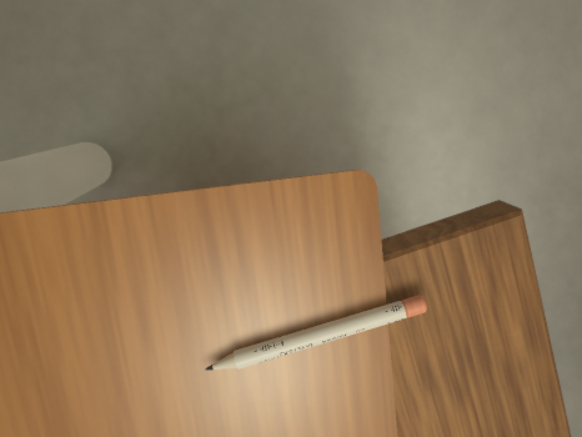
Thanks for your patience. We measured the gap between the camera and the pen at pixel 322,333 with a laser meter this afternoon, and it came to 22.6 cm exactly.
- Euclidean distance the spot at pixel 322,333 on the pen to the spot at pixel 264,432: 5.7 cm
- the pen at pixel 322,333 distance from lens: 22.6 cm
